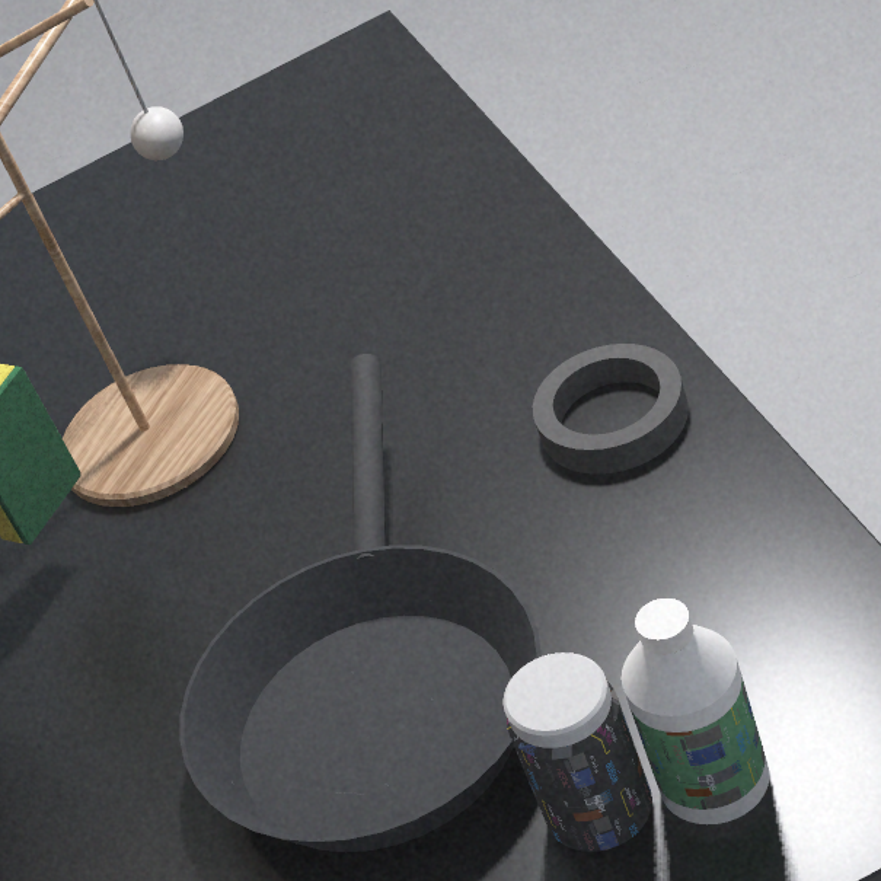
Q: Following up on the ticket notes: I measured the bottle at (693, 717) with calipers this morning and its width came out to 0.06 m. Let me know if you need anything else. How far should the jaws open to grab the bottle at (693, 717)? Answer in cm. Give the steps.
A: True size = 6.0 cm, as given
No estimate is needed, so the answer is 6.0 cm.
